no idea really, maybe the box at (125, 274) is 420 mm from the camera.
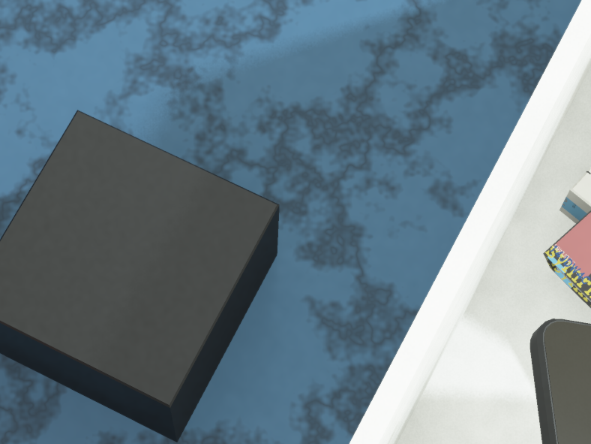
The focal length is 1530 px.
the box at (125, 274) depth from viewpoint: 650 mm
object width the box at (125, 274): 114 mm
